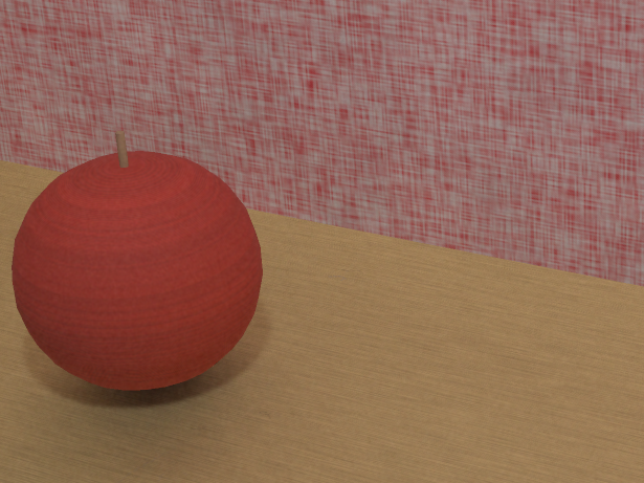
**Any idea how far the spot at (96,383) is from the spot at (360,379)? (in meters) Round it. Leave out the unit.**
0.08

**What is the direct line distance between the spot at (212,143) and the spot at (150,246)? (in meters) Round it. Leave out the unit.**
0.36

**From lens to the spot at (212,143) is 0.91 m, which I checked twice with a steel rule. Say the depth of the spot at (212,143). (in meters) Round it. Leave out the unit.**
0.91

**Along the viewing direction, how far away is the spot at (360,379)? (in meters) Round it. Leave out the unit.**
0.56

